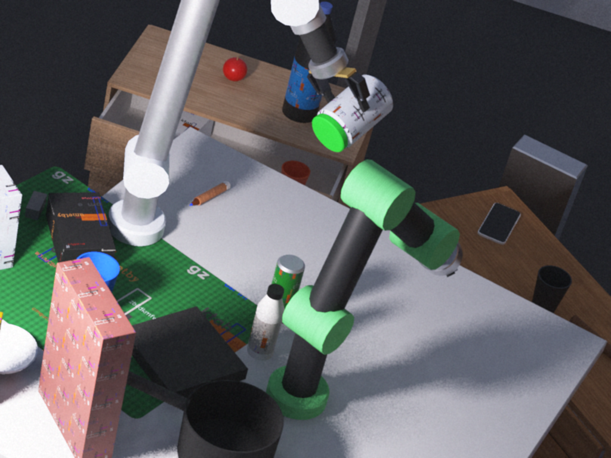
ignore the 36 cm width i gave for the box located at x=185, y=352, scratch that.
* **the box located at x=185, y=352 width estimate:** 17 cm.
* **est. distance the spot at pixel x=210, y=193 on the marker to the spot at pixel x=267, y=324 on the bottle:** 47 cm.
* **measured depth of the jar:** 309 cm.
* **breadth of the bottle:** 5 cm.
